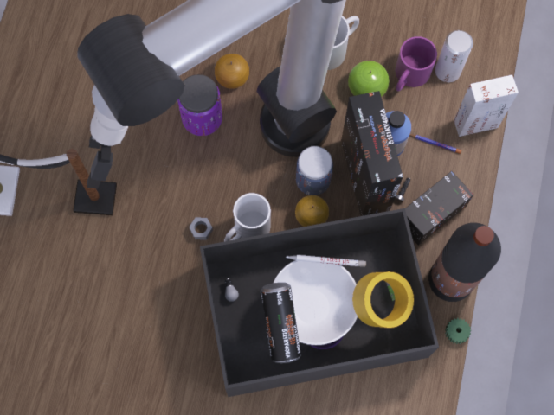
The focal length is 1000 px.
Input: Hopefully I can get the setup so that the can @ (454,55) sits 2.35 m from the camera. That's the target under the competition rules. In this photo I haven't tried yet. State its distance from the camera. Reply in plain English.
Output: In camera coordinates, the can @ (454,55) has a depth of 1.92 m.
